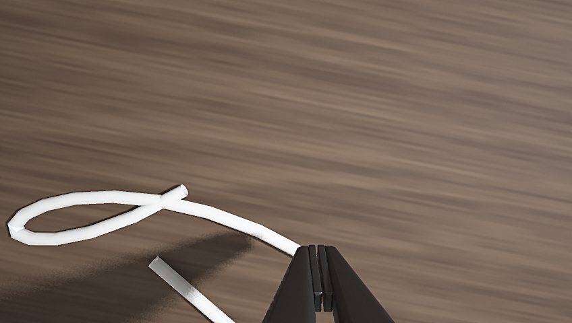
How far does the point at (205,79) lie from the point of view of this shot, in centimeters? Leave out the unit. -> 13.8
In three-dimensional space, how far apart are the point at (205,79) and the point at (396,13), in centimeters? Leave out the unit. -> 9
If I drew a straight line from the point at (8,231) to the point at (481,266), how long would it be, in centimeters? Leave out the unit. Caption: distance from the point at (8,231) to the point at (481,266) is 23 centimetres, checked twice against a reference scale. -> 23
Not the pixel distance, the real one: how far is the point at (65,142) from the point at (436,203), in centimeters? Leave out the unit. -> 17.9
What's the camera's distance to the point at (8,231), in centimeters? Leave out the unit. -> 14.7
